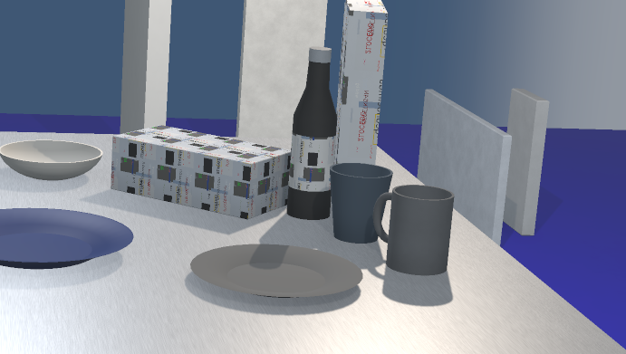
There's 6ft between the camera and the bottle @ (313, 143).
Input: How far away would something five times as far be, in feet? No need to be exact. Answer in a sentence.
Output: Going by the figure you gave, it's 30ft.
